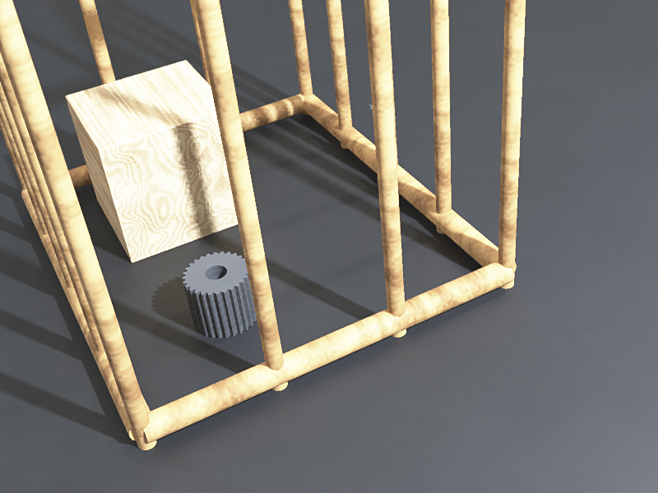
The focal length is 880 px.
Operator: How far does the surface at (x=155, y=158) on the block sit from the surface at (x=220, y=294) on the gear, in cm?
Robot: 7.4 cm
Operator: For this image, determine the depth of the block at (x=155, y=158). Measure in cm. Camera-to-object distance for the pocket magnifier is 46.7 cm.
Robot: 37.3 cm
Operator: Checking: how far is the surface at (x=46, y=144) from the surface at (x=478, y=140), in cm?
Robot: 26.7 cm
